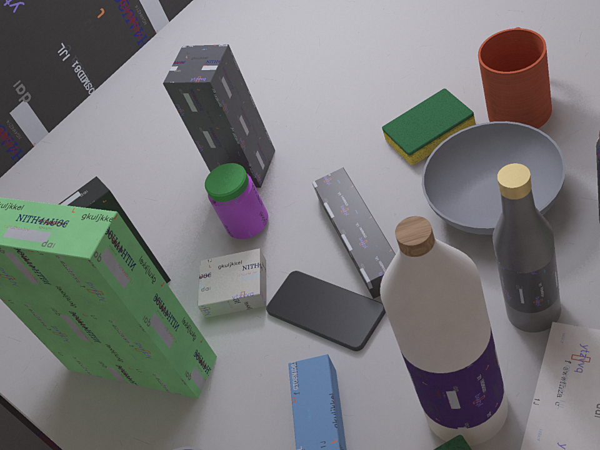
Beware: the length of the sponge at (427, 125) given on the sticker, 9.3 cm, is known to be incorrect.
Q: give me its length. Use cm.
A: 11.2
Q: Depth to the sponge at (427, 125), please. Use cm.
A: 118
